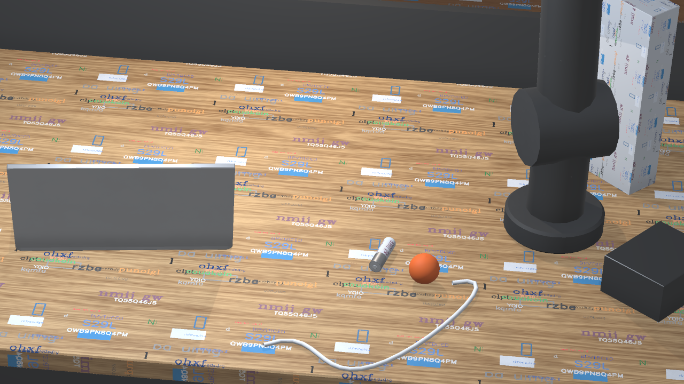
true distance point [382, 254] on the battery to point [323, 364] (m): 0.24
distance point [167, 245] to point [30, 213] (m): 0.2
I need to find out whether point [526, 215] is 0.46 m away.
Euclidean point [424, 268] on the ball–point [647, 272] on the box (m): 0.3
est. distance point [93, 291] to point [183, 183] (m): 0.2
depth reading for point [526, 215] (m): 3.06
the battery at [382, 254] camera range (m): 3
